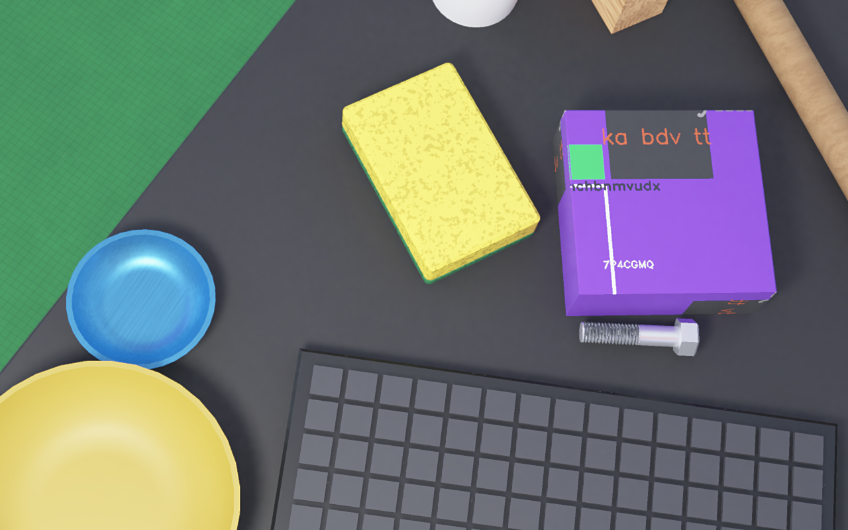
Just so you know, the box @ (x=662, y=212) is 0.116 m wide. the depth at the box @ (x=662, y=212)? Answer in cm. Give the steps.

Actual span = 11.6 cm (your figure)
Opposite edges: (558, 214), (766, 210)
Apparent span = √((766 - 558)² + (214 - 210)²) = 208 px
Focal length ≈ 1370 px
Depth = focal length · actual span / apparent span = 1370 · 11.6 / 208 = 76.4 cm
